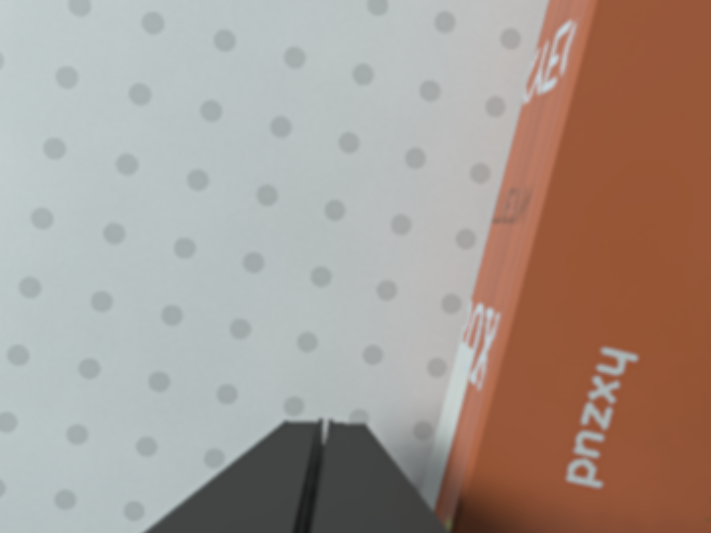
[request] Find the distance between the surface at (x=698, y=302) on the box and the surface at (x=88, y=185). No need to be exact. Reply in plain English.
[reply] About 10 cm, straight-line.
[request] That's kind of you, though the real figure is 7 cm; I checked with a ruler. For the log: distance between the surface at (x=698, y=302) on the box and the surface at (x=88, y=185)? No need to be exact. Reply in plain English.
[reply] Straight line: 7 cm.
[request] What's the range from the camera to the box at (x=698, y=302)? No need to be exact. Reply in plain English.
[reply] That's 7 cm.
